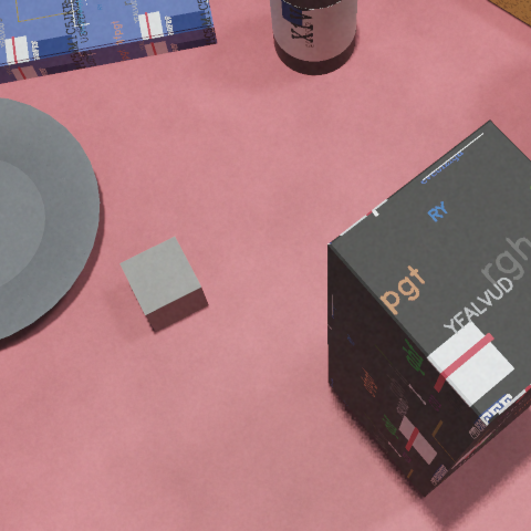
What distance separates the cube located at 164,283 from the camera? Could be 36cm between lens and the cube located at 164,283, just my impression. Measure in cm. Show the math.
True span: about 2.9 cm
Edge pixels: (137, 298), (191, 270)
Span in the image = sqrt((191 - 137)^2 + (298 - 270)^2) = 61 px
Focal length: about 960 px
Distance from the camera = focal length * true span / span in the image = 960 * 2.9 / 61 = 45.6 cm
